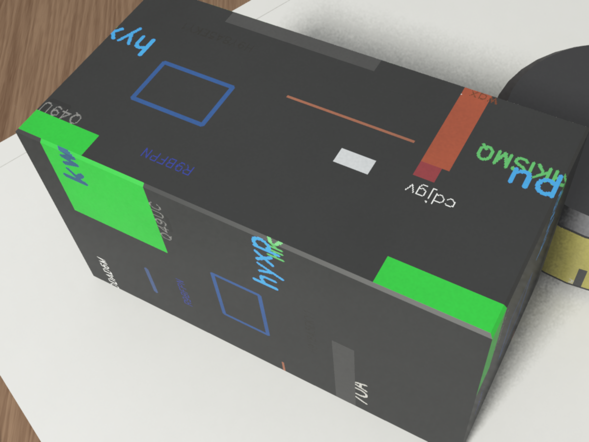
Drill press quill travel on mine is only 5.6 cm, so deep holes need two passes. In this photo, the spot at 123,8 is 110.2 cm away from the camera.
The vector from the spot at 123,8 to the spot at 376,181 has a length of 99.2 cm.
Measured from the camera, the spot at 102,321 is 25.9 cm away.
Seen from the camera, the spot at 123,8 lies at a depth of 110.2 cm.
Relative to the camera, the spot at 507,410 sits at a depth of 23.1 cm.
